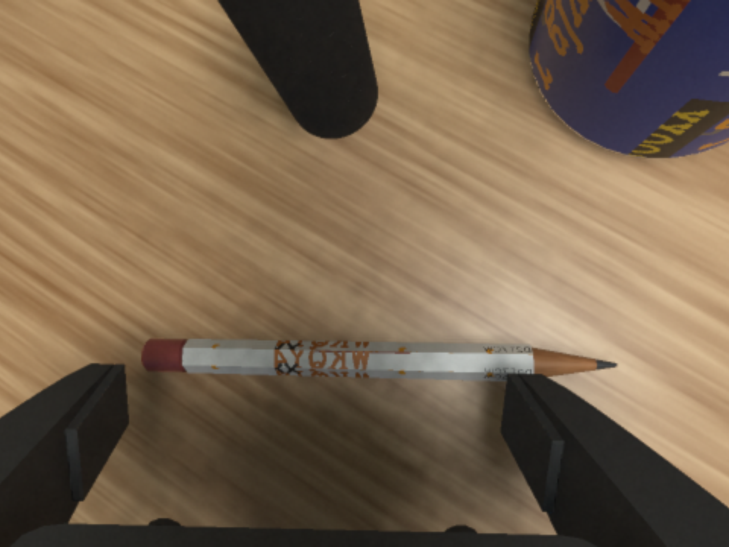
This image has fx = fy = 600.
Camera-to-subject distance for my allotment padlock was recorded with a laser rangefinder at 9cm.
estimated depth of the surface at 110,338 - 18.1cm
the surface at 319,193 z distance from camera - 17.8cm
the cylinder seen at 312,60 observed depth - 12.6cm
